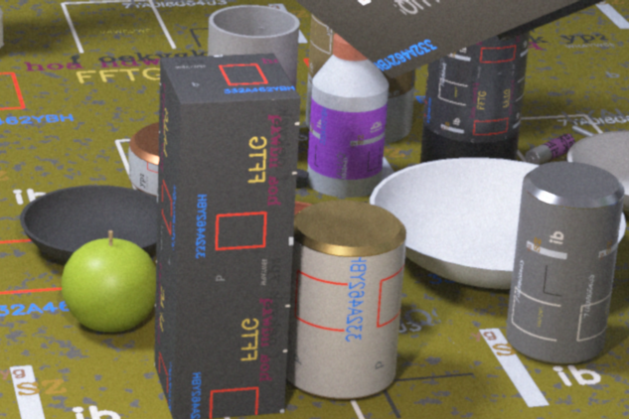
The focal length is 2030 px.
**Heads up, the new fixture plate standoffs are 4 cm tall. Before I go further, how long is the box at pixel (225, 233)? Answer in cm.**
23 cm

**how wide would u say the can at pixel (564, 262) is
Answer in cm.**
6 cm

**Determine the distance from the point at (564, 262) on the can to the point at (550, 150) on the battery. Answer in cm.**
34 cm

